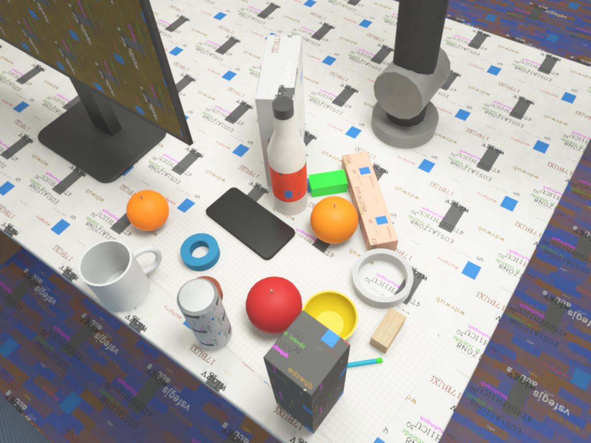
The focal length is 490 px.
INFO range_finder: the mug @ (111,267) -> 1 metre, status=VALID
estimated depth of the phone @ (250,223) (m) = 1.07
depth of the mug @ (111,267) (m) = 1
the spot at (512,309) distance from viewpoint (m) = 2.069
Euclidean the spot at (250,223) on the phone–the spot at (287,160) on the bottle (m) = 0.192
